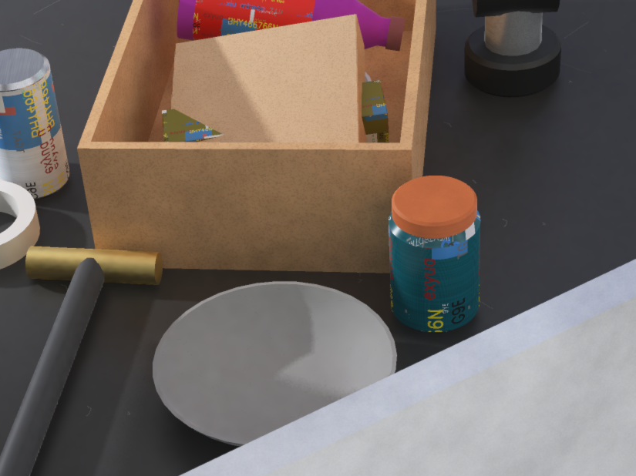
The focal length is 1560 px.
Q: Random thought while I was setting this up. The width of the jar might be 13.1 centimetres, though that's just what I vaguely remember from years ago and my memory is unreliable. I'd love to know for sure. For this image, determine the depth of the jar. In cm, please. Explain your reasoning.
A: Physical size ≈ 6.6 cm
Edge pixels: (389, 254), (479, 254)
Size in the image = 479 − 389 = 90 px
Depth = focal length × physical size ÷ size in the image = 1560 × 6.6 ÷ 90 = 114.4 cm
